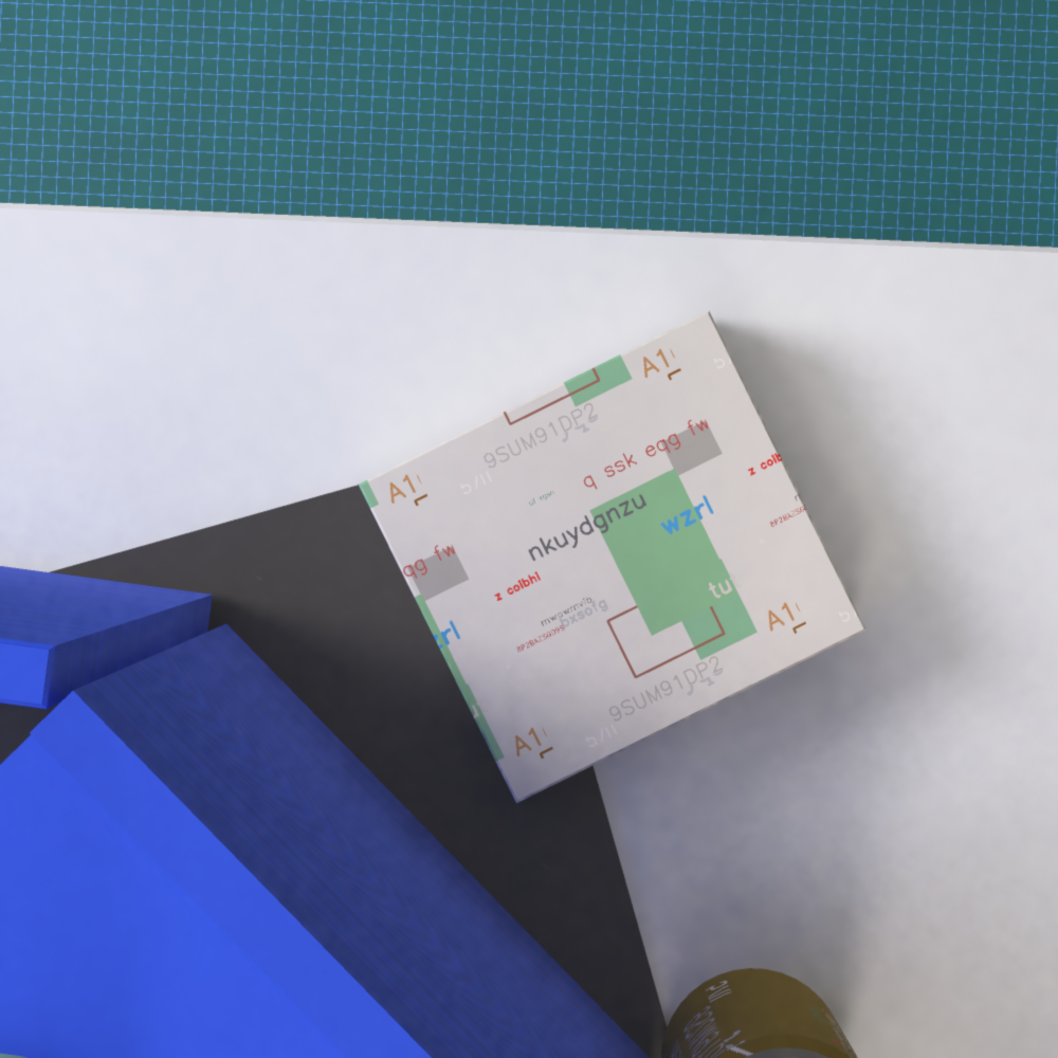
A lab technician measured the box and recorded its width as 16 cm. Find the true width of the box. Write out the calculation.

Real span ≈ 16.0 cm, as given
No estimate is needed, so the answer is 16.0 cm.
